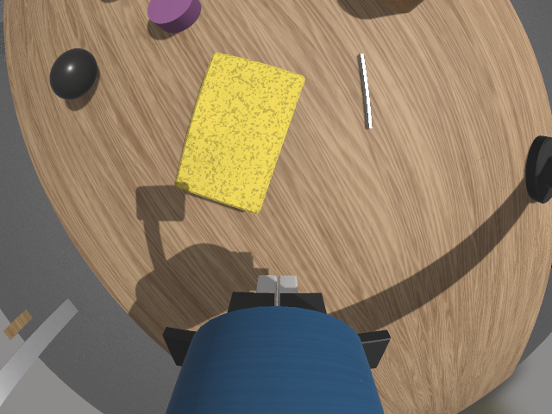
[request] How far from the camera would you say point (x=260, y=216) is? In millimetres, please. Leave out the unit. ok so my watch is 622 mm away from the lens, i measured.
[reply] 195
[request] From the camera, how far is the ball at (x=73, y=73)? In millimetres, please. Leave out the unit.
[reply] 119
